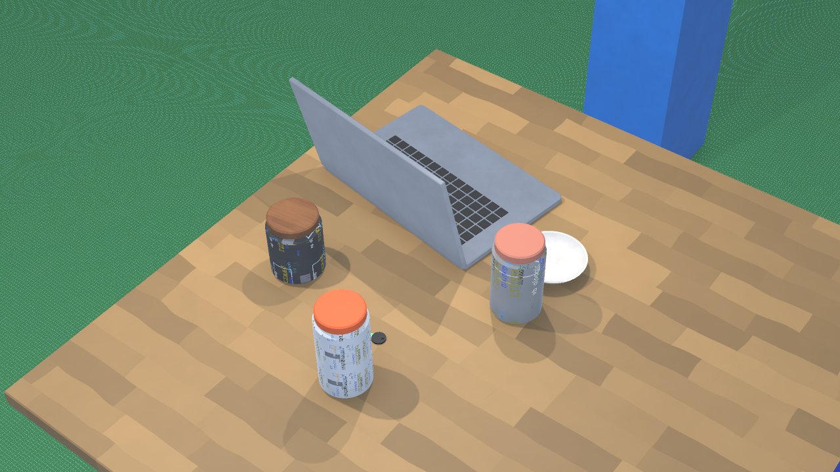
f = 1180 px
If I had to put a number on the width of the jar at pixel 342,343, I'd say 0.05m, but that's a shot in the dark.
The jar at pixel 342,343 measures 0.07m across.
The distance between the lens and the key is 1.68m.
